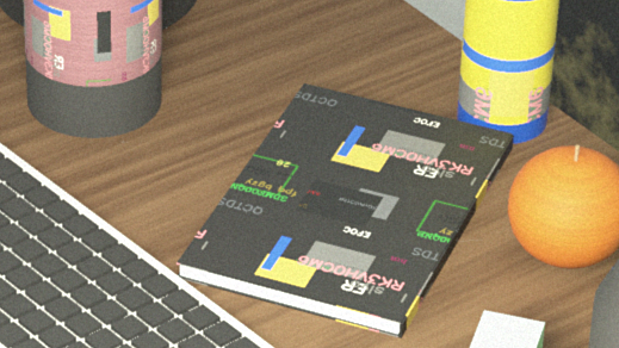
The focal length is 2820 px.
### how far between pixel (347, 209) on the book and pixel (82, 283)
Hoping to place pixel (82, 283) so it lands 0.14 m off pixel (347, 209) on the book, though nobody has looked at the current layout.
~0.18 m

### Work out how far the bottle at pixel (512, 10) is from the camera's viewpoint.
Depth: 1.75 m.

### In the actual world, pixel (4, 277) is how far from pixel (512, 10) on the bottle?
About 0.36 m apart.

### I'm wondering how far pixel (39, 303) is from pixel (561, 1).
About 0.83 m apart.

